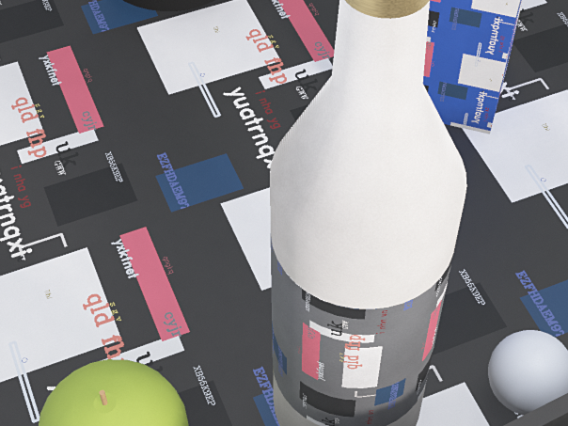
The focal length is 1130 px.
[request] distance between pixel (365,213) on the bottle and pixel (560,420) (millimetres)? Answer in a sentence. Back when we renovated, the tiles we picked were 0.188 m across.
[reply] The straight-line distance between pixel (365,213) on the bottle and pixel (560,420) is 164 mm.
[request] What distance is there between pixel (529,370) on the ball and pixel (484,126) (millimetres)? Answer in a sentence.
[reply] Taking depth into account, pixel (529,370) on the ball and pixel (484,126) are 188 mm apart.
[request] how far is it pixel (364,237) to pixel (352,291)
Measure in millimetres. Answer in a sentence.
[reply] Taking depth into account, pixel (364,237) and pixel (352,291) are 32 mm apart.
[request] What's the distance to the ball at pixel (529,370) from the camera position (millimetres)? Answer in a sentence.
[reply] Measured from the camera, the ball at pixel (529,370) is 551 mm away.
